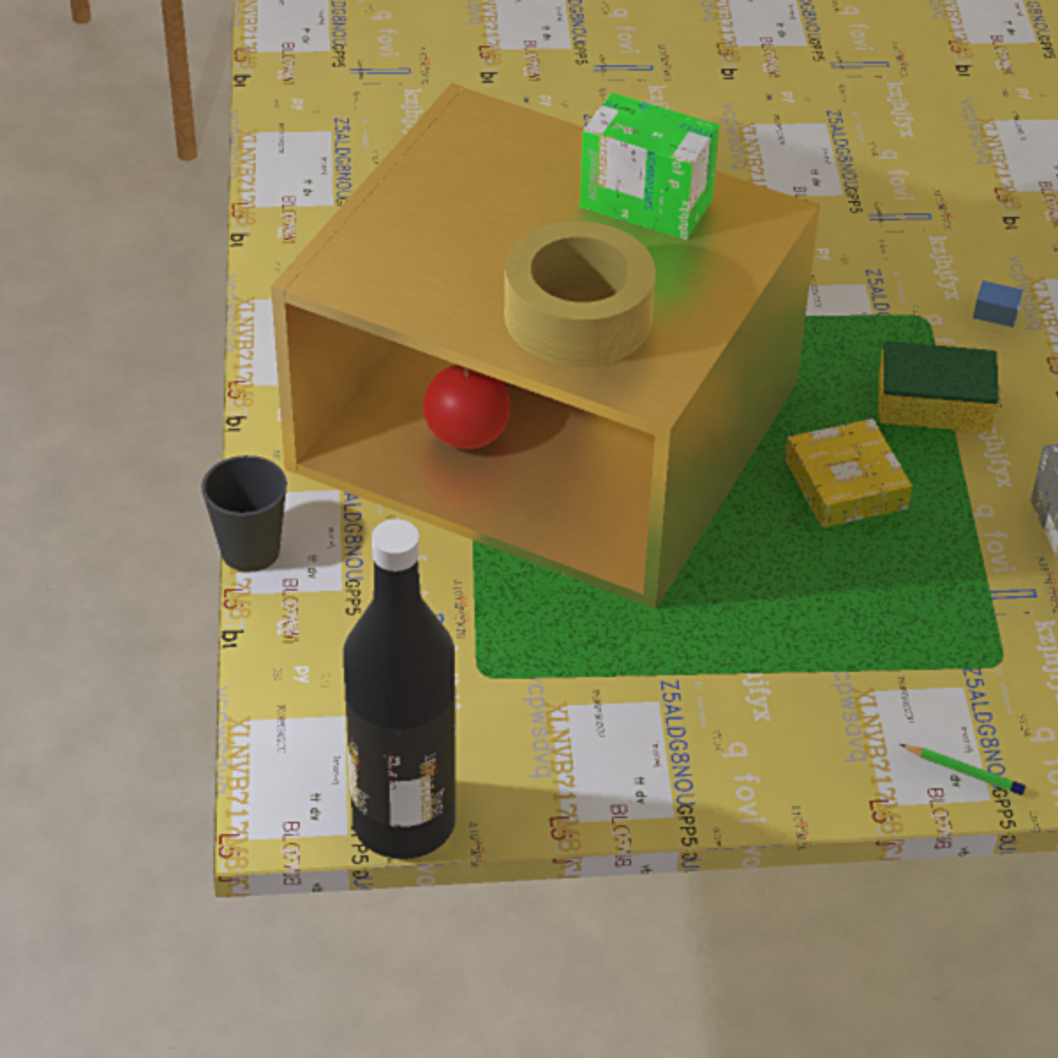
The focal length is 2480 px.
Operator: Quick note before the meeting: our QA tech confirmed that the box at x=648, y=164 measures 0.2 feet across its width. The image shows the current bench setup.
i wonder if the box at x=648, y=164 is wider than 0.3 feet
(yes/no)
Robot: no
